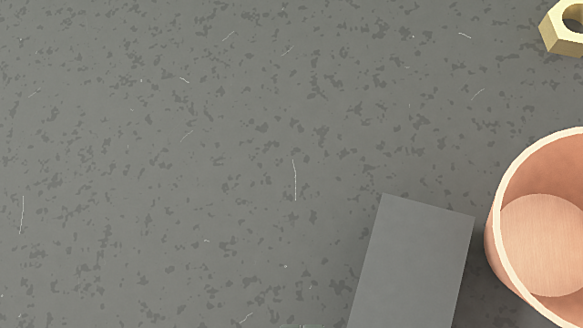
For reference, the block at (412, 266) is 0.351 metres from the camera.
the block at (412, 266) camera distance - 0.351 metres
